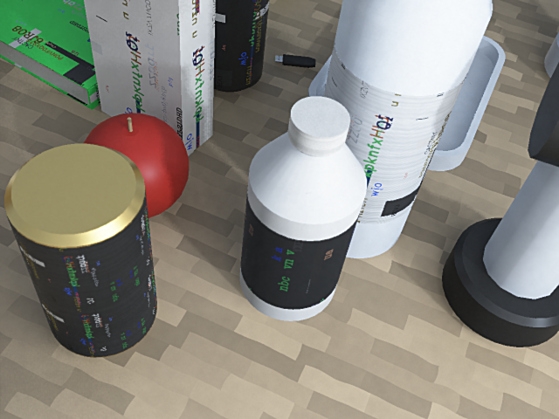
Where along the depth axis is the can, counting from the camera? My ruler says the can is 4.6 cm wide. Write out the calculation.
Physical span ≈ 4.6 cm (given)
Endpoints: (29, 272), (148, 226)
Span in the image = √((148 − 29)² + (272 − 226)²) = 128 px
Focal length ≈ 630 px
Depth = focal length × physical span ÷ span in the image = 630 × 4.6 ÷ 128 = 22.6 cm
